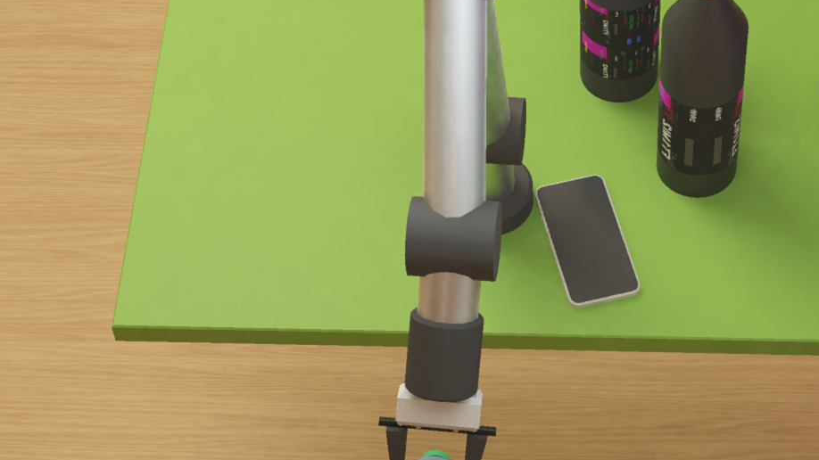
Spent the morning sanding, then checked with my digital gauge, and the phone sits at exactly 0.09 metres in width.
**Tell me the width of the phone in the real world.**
0.09 metres

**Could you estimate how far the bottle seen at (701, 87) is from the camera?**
2.7 metres

